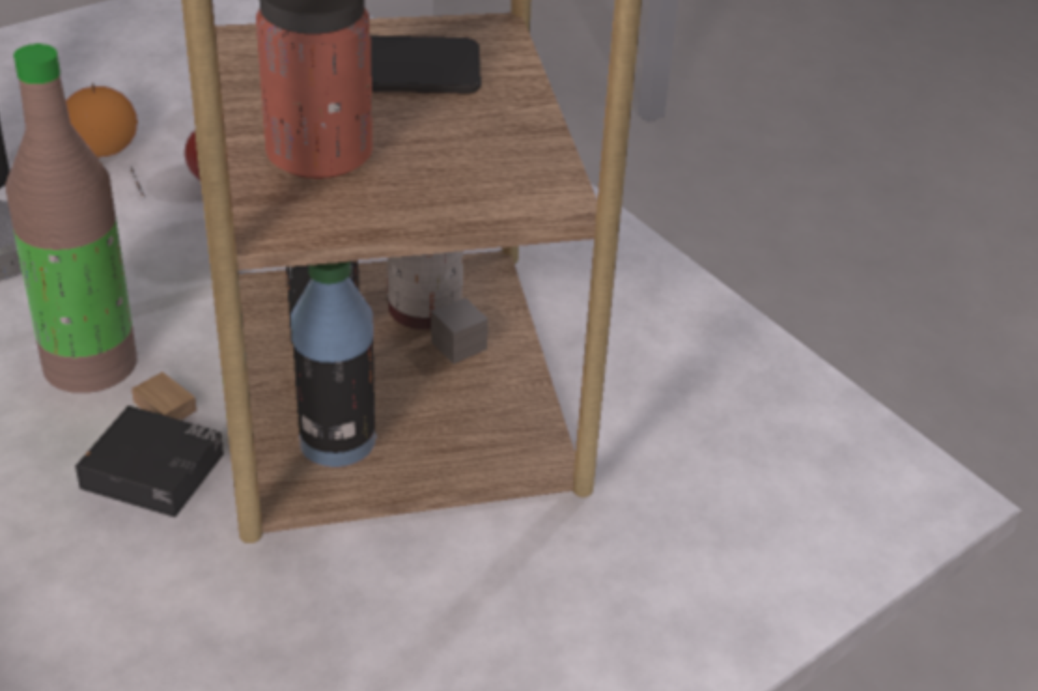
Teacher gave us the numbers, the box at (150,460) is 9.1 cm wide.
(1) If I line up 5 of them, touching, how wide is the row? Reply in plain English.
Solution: It works out to 45.5 cm.
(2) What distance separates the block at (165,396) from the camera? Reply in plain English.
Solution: The camera is separated from the block at (165,396) by 123.9 cm.
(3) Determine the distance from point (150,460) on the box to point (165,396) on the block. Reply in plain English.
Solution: Between point (150,460) on the box and point (165,396) on the block, the distance is 8.5 cm.
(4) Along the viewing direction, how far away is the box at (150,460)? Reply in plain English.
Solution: The camera is separated from the box at (150,460) by 116.7 cm.
